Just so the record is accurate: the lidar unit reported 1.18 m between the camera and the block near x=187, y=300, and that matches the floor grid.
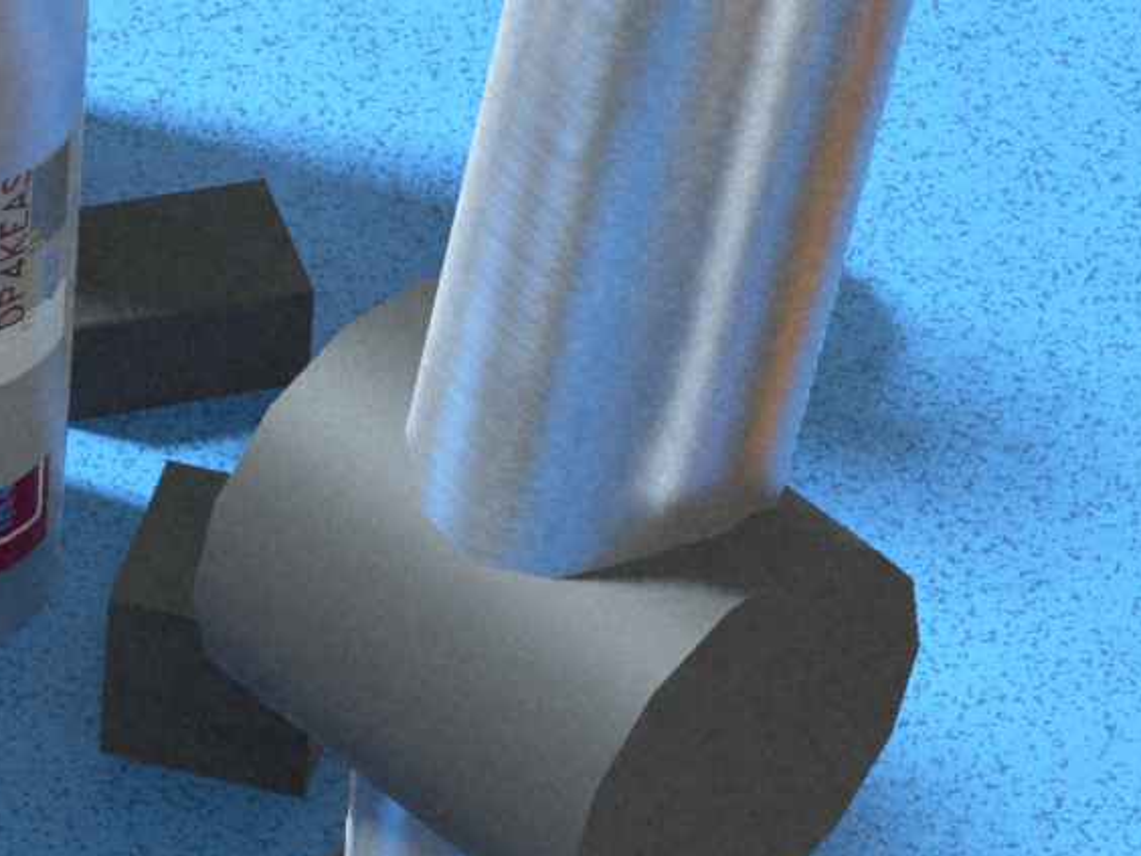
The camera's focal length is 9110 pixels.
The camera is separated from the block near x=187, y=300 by 1.18 m.
